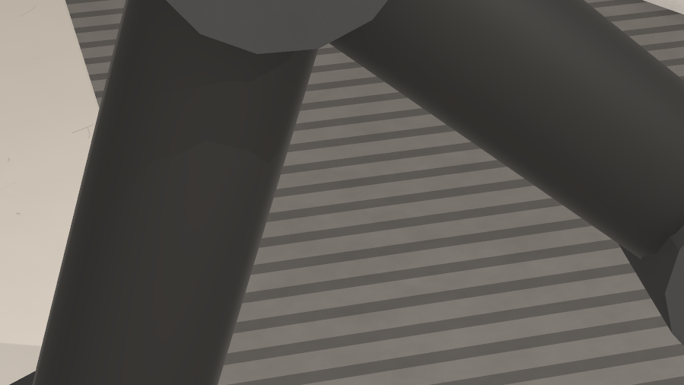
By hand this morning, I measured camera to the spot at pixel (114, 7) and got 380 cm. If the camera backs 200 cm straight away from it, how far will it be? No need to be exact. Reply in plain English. Going by the figure you gave, it's 580 cm.
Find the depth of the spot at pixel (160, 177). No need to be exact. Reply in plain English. Measured from the camera, the spot at pixel (160, 177) is 71 cm away.
